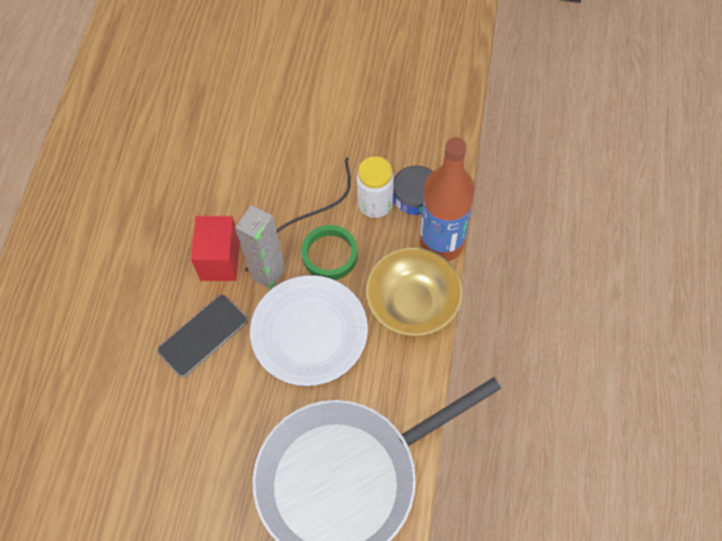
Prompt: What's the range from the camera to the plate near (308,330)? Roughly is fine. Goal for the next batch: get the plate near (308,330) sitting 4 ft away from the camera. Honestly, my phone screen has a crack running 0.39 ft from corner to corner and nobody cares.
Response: 5 ft or so.

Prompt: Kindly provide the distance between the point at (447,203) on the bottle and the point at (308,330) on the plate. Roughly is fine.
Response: I'd say 1 ft.

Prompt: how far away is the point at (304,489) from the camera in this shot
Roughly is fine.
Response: Close to 4 ft.

